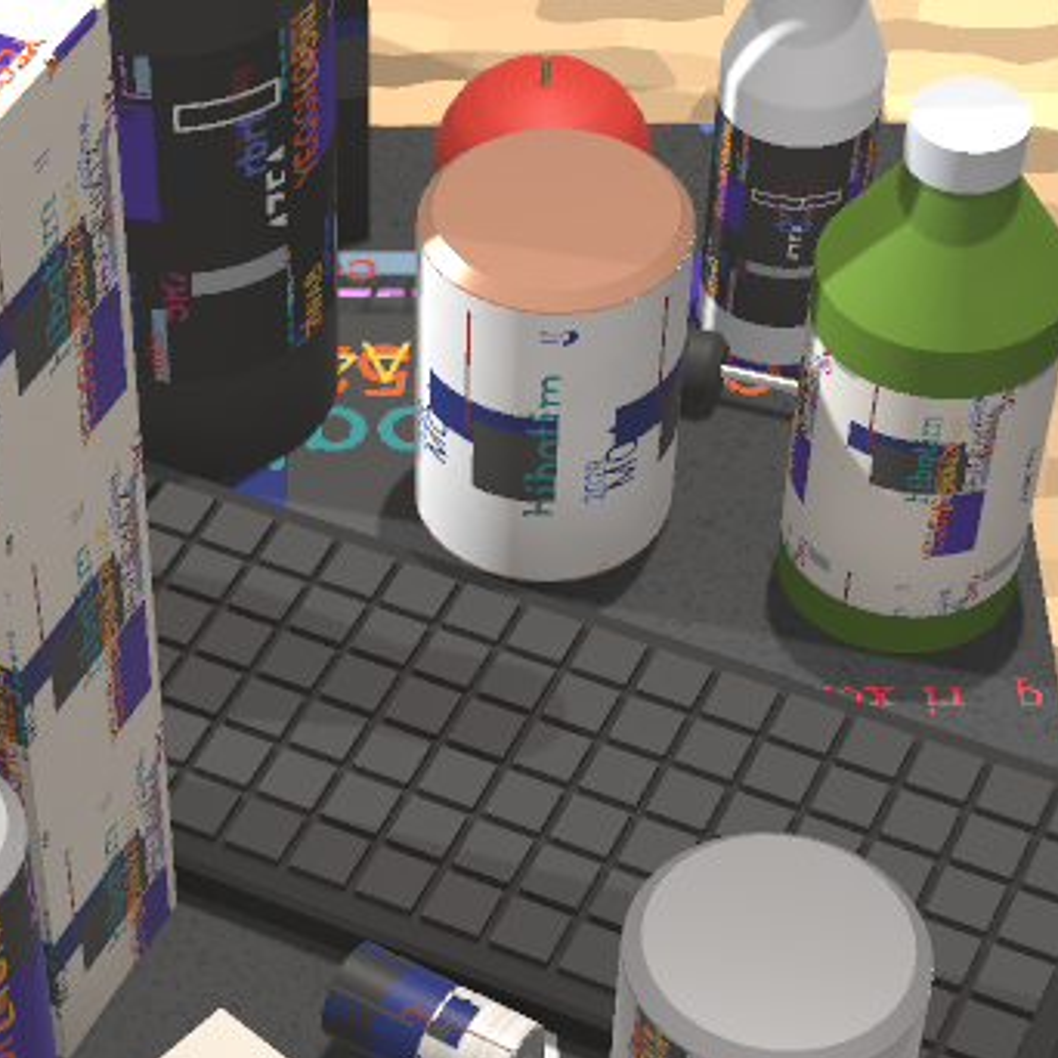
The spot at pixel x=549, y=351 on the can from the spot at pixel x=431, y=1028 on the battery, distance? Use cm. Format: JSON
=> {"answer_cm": 18.6}
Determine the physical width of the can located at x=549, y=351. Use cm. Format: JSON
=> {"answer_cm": 7.2}
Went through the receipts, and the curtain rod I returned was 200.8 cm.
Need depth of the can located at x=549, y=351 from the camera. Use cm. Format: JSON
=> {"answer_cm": 88.6}
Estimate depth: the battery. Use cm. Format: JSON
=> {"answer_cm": 82.9}
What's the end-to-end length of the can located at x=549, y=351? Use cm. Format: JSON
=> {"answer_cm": 12.5}
